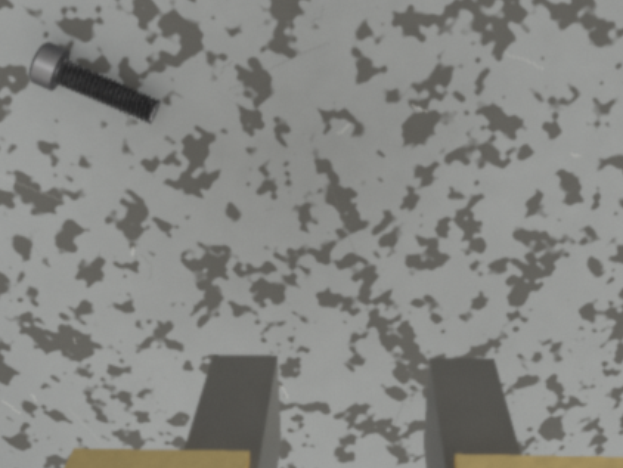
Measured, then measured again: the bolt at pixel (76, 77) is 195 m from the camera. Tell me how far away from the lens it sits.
That 195 m doesn't fit this picture. I'd estimate 195 mm.
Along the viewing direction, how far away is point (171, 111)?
207 mm
